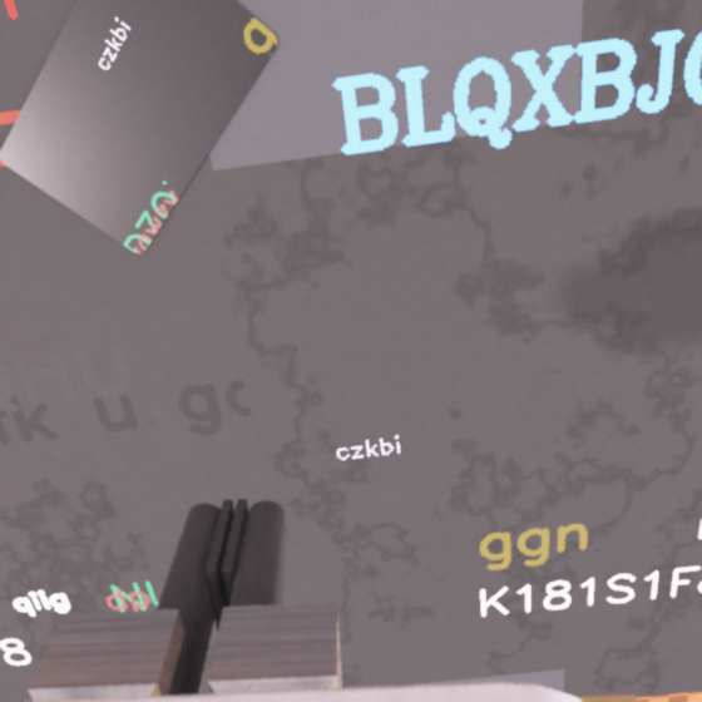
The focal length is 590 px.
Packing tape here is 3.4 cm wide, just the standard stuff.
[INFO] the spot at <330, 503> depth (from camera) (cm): 25
